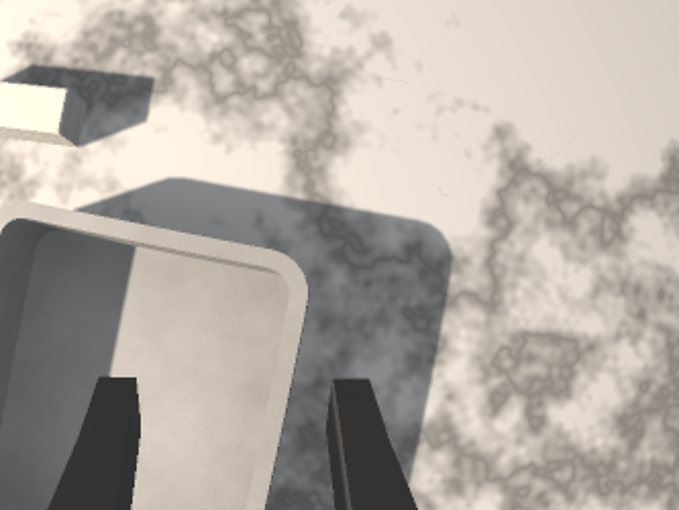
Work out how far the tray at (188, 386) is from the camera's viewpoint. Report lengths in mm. 334 mm
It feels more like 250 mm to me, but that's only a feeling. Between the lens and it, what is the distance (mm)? 334 mm
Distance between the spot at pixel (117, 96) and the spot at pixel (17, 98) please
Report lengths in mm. 50 mm
